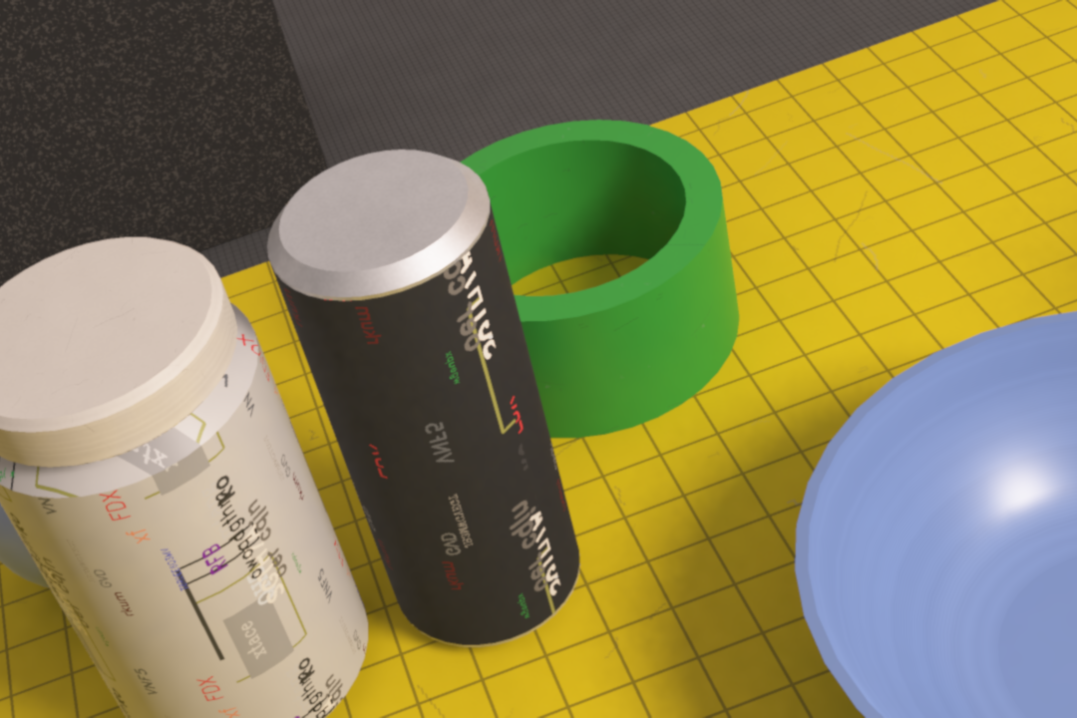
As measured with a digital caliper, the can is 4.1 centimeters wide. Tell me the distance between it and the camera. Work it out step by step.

Real span ≈ 4.1 cm (your figure)
Opposite edges: (331, 425), (533, 372)
Span in pixels = sqrt((533 - 331)^2 + (425 - 372)^2) = 209 px
Focal length ≈ 1670 px
Depth = focal length * real span / span in pixels = 1670 * 4.1 / 209 = 32.8 cm
